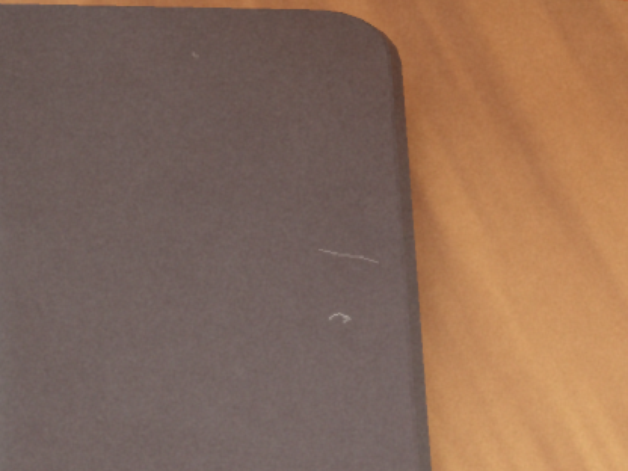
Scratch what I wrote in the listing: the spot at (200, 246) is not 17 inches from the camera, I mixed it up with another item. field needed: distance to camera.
15 inches.
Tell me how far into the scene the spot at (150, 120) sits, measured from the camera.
15.6 inches.
